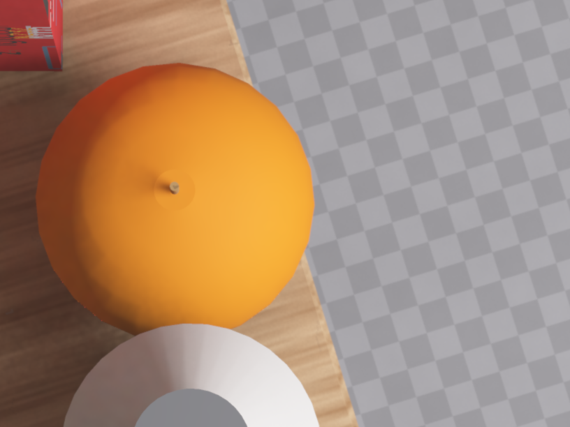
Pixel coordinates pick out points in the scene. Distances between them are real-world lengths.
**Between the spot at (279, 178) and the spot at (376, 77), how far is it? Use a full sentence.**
The direct distance between the spot at (376, 77) and the spot at (279, 178) works out to 882 millimetres.

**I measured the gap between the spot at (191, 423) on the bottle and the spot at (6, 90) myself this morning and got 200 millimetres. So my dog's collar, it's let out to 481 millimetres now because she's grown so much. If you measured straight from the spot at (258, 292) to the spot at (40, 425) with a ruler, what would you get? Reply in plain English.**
Straight-line distance, the spot at (258, 292) to the spot at (40, 425): 88 millimetres.

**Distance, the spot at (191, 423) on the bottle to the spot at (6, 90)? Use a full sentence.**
The straight-line distance between the spot at (191, 423) on the bottle and the spot at (6, 90) is 200 millimetres.

